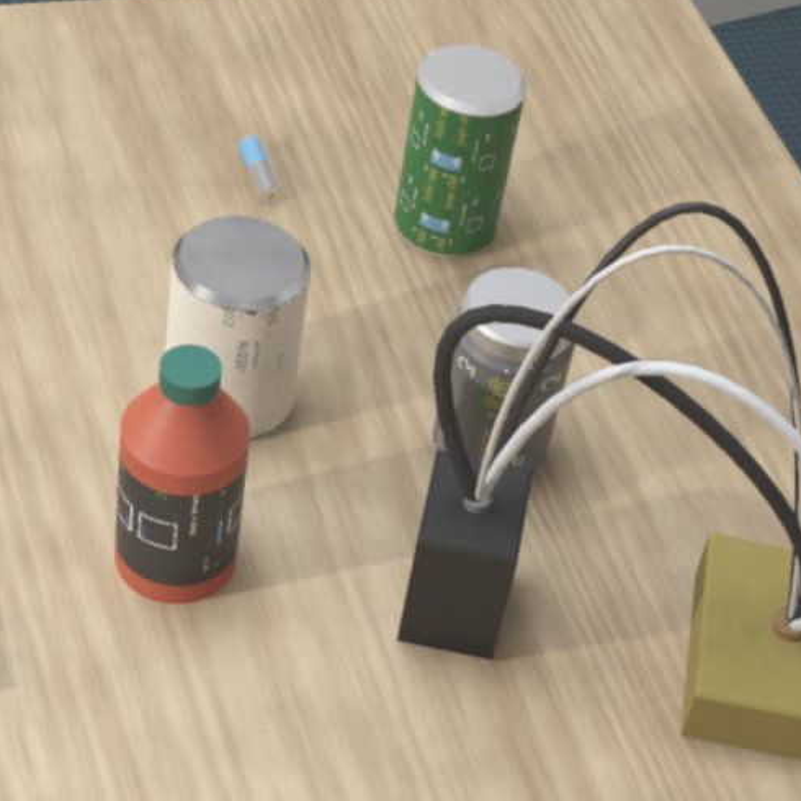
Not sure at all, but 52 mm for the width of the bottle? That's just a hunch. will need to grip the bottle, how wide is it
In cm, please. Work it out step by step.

Depth ≈ 105.7 cm
Opposite edges: (117, 471), (243, 477)
Size in the image = √((243 - 117)² + (477 - 471)²) = 126 px
Focal length ≈ 2120 px
True size = depth × size in the image / focal length = 105.7 × 126 / 2120 = 6.3 cm
